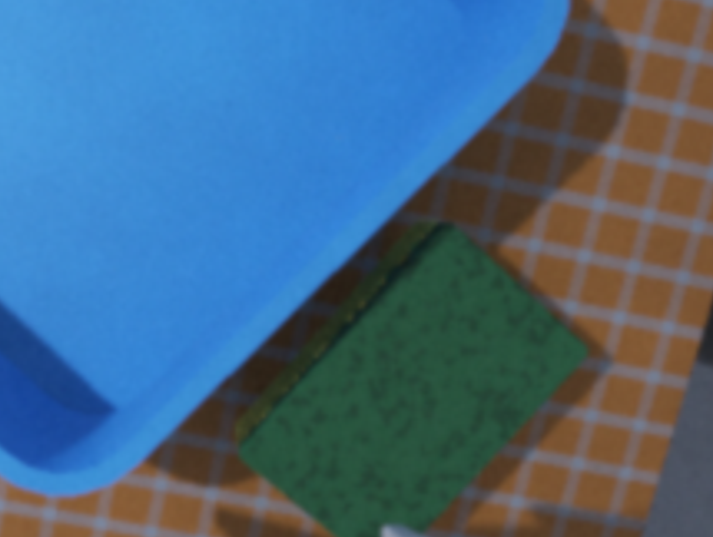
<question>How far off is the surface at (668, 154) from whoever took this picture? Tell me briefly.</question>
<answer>The camera depth at the surface at (668, 154) is 23.5 centimetres.</answer>
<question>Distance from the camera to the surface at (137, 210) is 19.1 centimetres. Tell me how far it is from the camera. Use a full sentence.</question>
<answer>Seen from the camera, the surface at (137, 210) lies at a depth of 19.1 centimetres.</answer>
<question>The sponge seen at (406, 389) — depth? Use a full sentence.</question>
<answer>Measured from the camera, the sponge seen at (406, 389) is 19.4 centimetres away.</answer>
